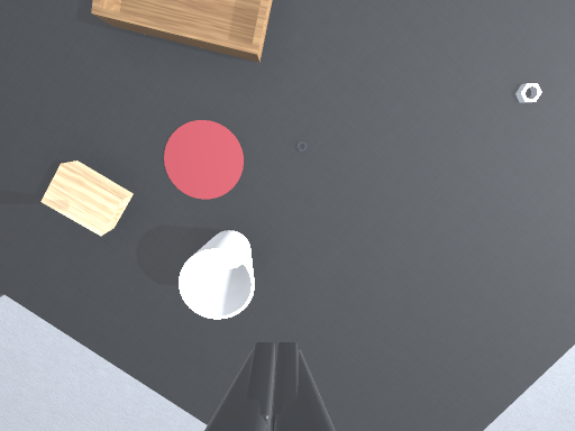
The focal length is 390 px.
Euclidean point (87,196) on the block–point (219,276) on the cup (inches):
6.3
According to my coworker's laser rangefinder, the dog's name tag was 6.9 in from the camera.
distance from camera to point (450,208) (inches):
17.6
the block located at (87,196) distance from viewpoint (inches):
15.8
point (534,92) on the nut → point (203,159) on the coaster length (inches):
14.2
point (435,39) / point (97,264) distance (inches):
17.6
